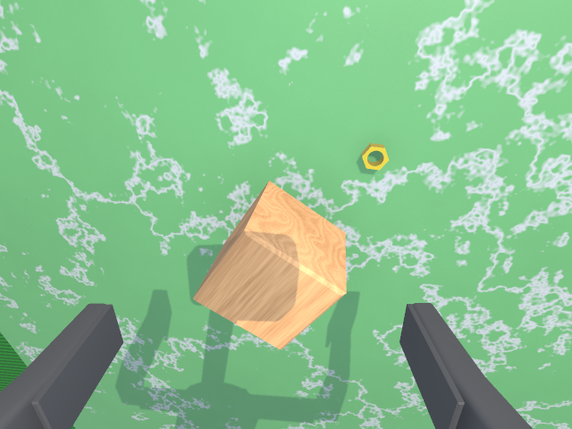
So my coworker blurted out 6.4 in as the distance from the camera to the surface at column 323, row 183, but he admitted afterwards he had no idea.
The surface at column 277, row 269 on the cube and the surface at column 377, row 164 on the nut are 2.4 in apart.
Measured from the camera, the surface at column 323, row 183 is 5.7 in away.
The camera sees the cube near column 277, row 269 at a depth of 4.5 in.
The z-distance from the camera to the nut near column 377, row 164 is 5.2 in.
